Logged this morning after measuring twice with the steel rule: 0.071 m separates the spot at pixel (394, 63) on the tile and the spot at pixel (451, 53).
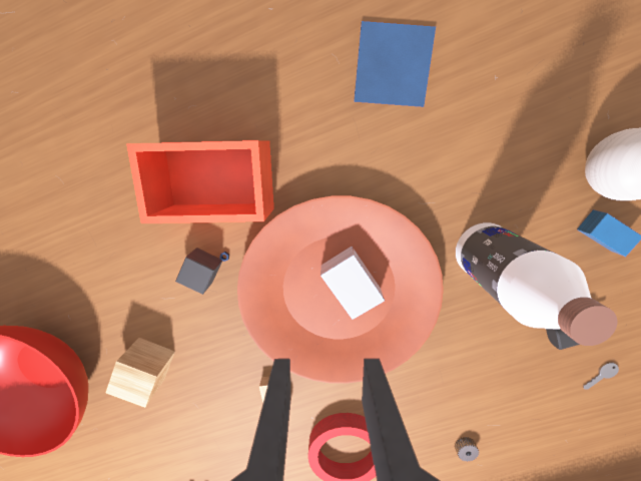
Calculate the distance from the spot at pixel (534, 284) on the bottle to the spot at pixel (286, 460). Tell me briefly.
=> 0.523 m
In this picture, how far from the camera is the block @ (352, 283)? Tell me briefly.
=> 0.449 m from the camera.
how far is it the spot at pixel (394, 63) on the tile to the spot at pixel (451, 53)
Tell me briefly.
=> 0.071 m
